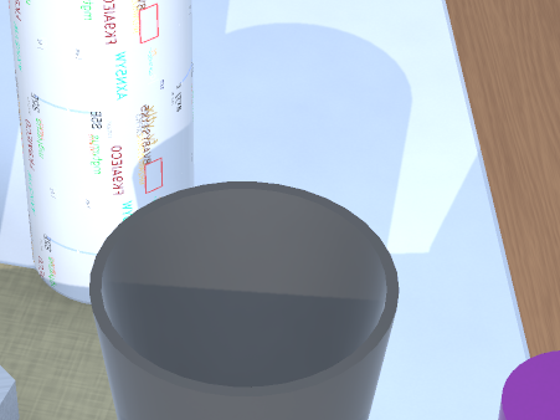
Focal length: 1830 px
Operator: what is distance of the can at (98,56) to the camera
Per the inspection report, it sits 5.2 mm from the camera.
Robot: 5.2 mm can't be right. It looks like about 511 mm.
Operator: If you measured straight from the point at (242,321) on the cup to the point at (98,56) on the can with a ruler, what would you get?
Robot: 84 mm
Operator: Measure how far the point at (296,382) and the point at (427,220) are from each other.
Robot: 201 mm
